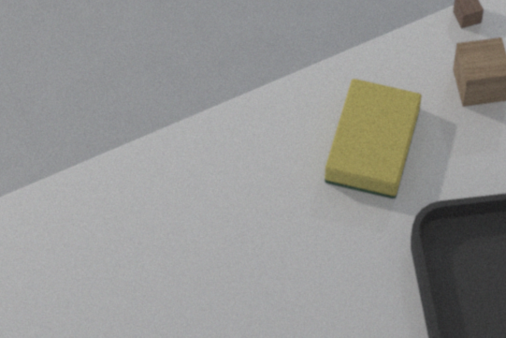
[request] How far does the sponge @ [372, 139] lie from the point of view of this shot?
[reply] 1.82 m
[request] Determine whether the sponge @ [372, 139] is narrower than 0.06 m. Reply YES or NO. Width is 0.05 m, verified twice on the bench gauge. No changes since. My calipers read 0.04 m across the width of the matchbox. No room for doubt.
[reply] YES
